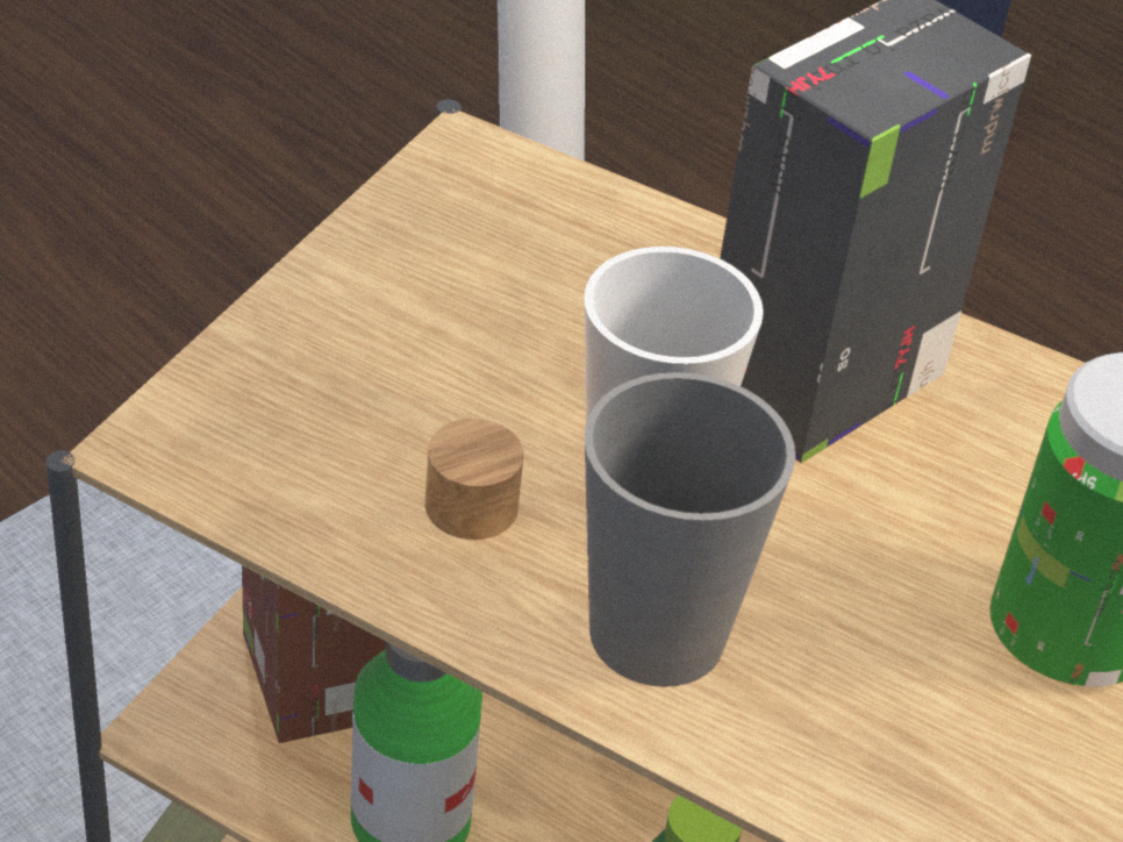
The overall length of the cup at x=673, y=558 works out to 11.8 cm.
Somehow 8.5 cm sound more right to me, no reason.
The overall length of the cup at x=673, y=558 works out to 11.8 cm.
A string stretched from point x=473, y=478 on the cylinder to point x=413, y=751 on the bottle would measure 14.3 cm.
